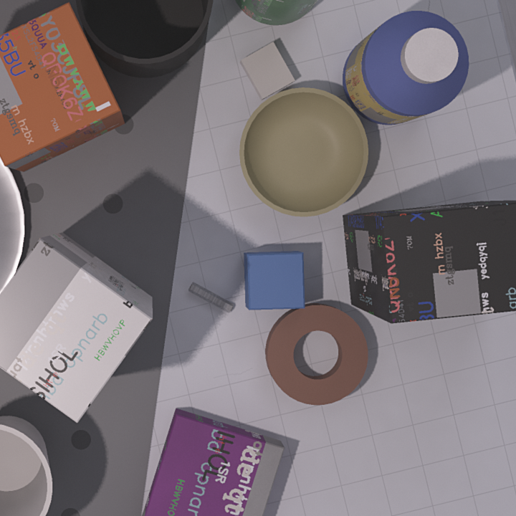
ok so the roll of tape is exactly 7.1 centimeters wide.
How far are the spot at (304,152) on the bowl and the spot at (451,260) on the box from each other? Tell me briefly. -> Straight line: 18.6 centimeters.
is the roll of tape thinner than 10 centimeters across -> yes
